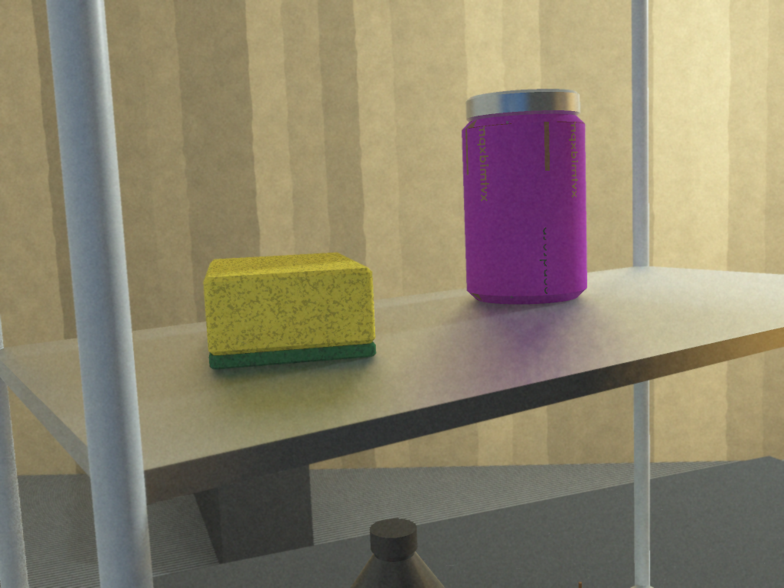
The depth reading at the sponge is 0.349 m.
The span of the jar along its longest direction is 0.13 m.
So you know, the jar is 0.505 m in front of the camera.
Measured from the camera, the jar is 0.505 m away.
